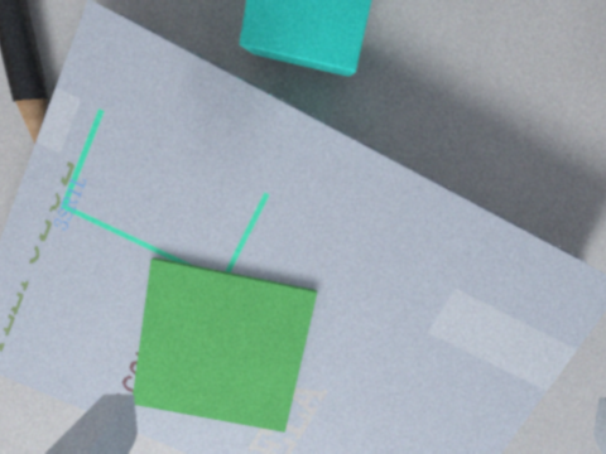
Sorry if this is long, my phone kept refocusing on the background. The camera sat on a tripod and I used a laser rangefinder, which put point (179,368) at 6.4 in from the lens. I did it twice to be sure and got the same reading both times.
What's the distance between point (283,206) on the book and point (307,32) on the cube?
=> 2 in
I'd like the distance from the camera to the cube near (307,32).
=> 5.1 in
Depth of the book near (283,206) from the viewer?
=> 5.9 in
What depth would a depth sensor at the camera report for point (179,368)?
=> 6.4 in
